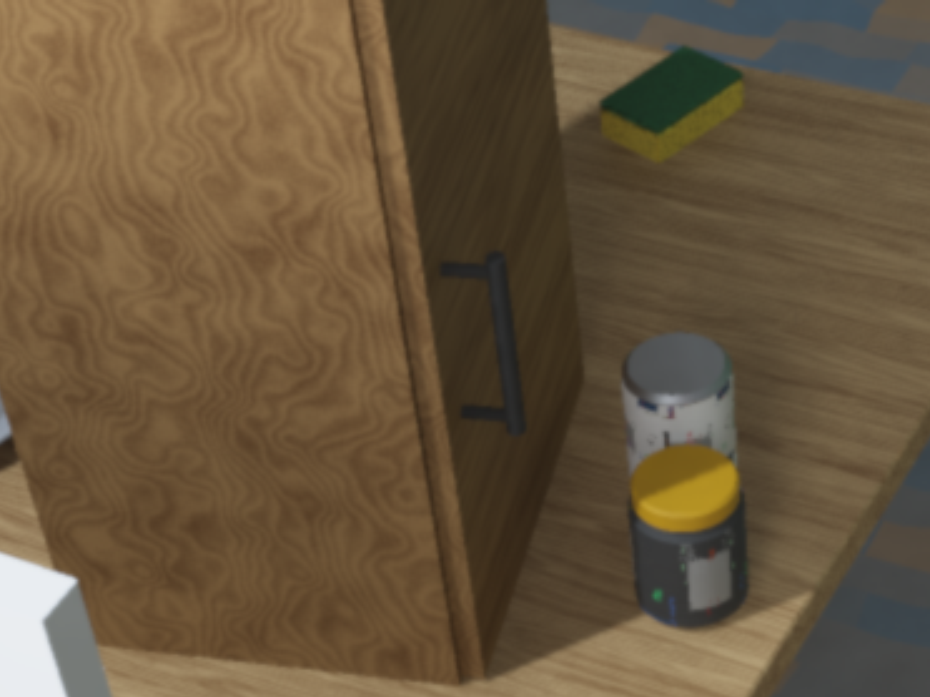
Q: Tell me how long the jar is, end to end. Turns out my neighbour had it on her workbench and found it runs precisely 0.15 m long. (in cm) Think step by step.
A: Physical span = 15.0 cm (as stated)
Answer: 15.0 cm
